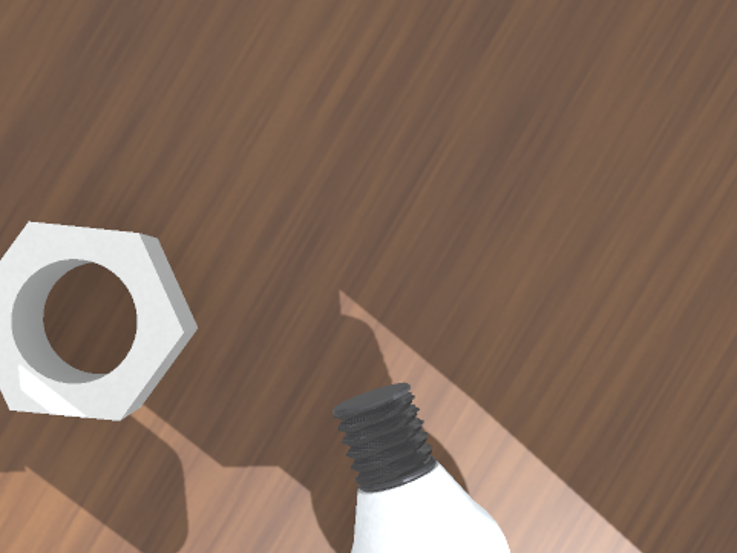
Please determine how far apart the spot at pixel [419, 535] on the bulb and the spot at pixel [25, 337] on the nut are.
6 centimeters
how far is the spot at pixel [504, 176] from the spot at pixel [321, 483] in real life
5 centimeters
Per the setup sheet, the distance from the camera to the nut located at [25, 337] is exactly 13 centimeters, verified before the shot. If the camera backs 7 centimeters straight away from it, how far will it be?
20 centimeters
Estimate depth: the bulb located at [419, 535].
12 centimeters
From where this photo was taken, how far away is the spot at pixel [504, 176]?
14 centimeters
